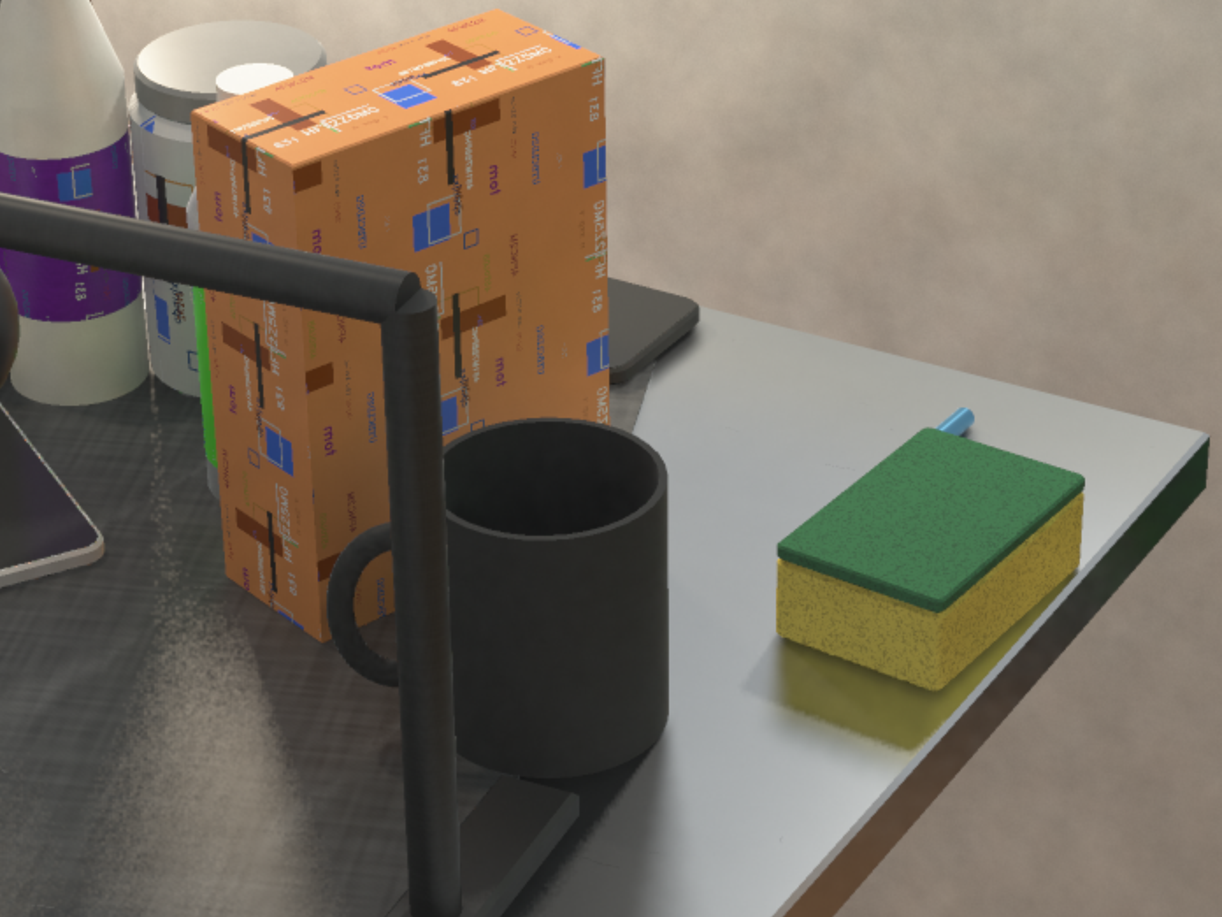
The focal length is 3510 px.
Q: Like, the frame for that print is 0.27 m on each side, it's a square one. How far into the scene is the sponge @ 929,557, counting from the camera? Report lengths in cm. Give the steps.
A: Actual size ≈ 8.0 cm
Edge pixels: (861, 478), (1001, 634)
Size in the image = √((1001 − 861)² + (634 − 478)²) = 210 px
Depth = focal length × actual size / size in the image = 3510 × 8.0 / 210 = 133.7 cm
